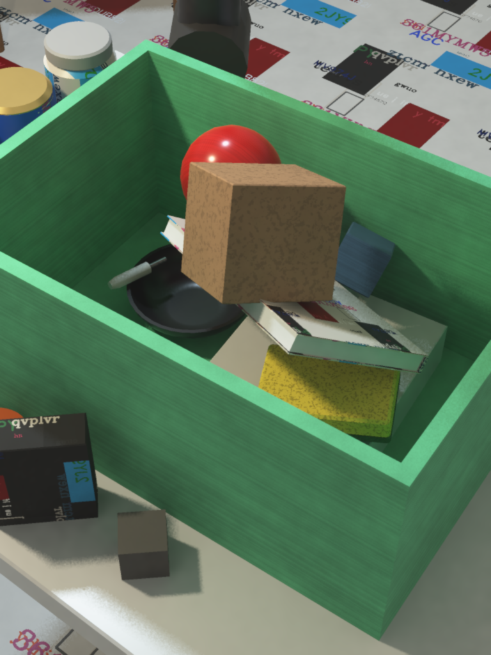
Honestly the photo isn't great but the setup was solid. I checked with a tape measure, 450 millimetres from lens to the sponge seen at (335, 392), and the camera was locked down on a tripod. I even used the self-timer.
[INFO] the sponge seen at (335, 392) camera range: 450 millimetres
